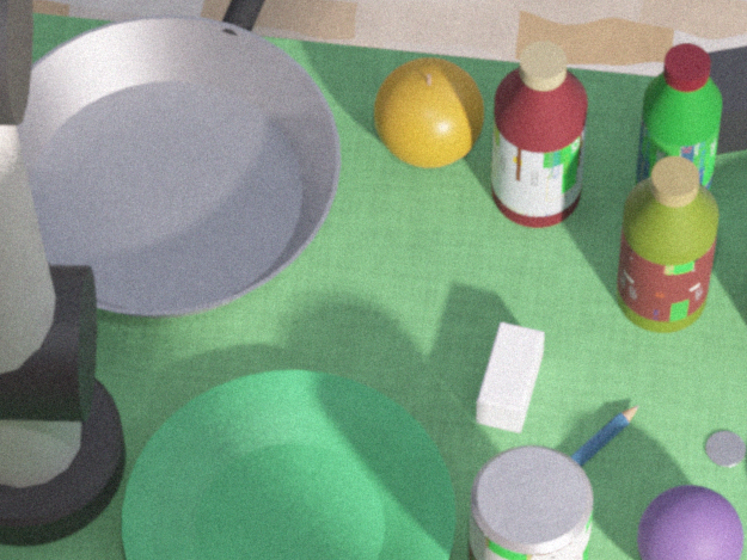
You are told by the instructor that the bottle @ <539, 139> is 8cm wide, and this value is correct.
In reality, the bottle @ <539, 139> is 8cm wide.
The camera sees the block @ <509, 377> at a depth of 276cm.
